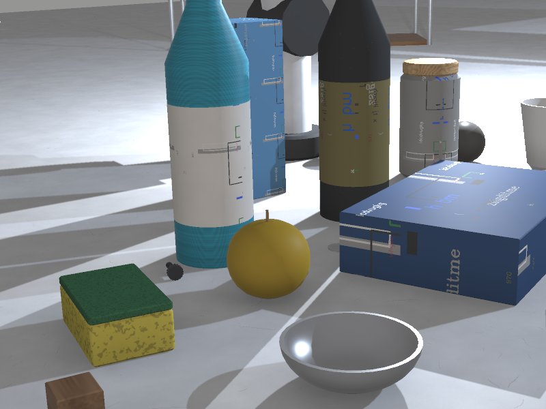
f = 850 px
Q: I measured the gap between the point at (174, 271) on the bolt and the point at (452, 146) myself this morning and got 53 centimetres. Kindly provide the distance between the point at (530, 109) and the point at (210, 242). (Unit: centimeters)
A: 62 centimetres
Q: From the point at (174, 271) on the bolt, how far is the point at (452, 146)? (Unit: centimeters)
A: 53 centimetres
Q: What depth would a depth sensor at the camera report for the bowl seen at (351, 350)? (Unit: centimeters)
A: 70 centimetres
